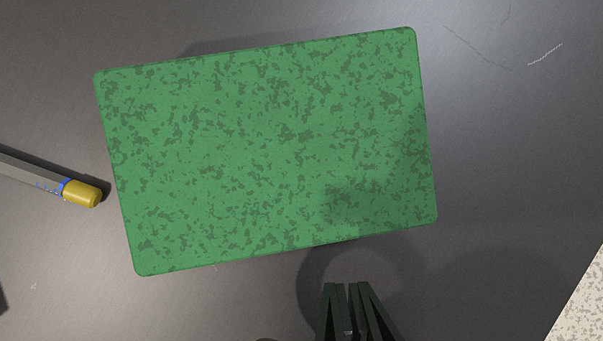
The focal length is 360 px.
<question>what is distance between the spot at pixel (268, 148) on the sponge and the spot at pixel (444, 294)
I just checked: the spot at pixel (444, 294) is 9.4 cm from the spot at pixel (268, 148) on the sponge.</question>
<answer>It comes to 9.4 cm.</answer>
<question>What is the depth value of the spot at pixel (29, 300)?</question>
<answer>12.4 cm from the camera.</answer>
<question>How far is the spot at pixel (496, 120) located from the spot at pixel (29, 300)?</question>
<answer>I get 17.8 cm.</answer>
